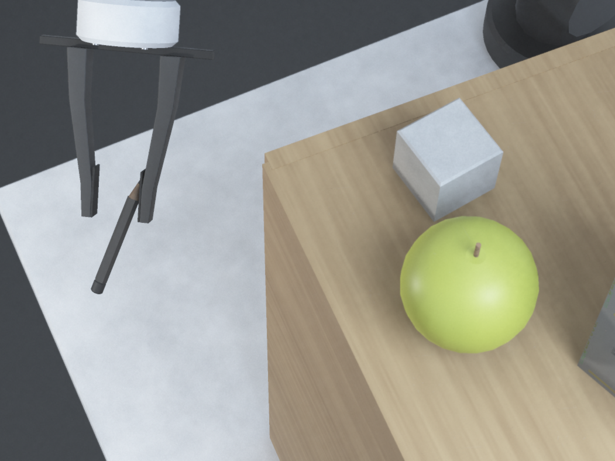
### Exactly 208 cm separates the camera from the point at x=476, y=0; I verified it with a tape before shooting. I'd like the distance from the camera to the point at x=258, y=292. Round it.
112 cm

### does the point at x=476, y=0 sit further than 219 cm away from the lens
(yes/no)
No

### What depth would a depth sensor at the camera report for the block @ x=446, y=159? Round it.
69 cm

